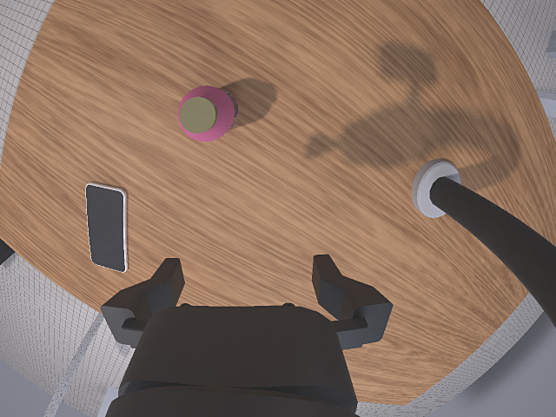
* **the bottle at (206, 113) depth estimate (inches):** 8
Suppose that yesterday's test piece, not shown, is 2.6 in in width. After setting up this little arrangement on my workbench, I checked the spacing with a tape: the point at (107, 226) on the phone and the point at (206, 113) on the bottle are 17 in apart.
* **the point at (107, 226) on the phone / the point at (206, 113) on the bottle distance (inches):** 17
